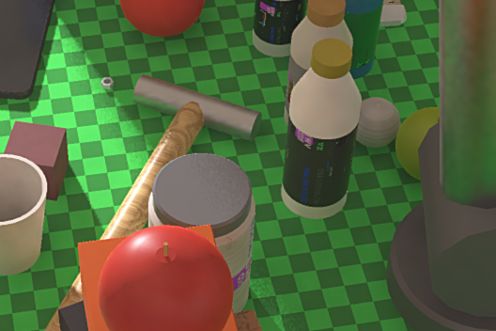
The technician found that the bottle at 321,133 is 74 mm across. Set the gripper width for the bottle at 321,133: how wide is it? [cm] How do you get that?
True span = 7.4 cm, as given
So the width is 7.4 cm.
